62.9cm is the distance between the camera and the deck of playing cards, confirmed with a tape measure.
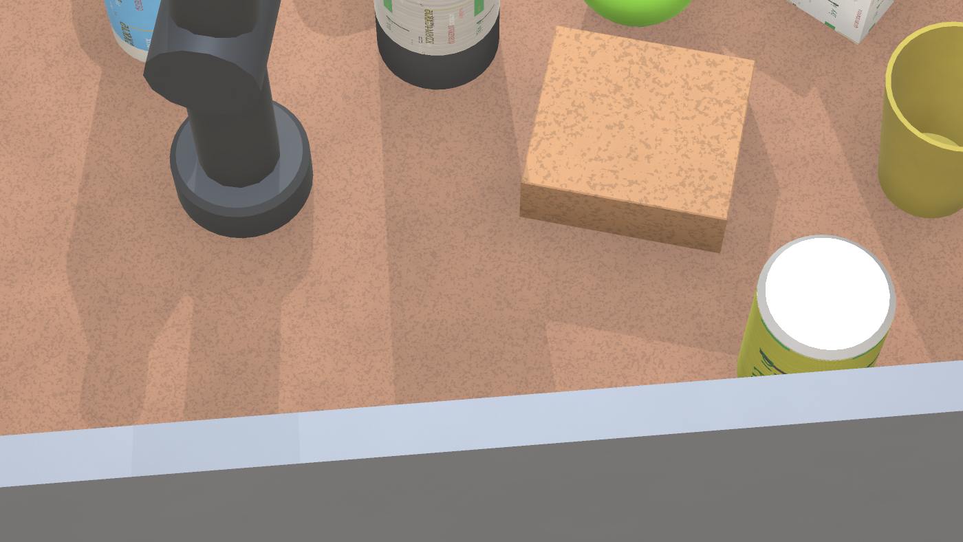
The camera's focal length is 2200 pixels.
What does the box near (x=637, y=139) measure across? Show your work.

Distance ≈ 128.4 cm
Opposite edges: (535, 119), (738, 157)
Size in the image = √((738 - 535)² + (157 - 119)²) = 207 px
Physical size = distance × size in the image / focal length = 128.4 × 207 / 2200 = 12.1 cm
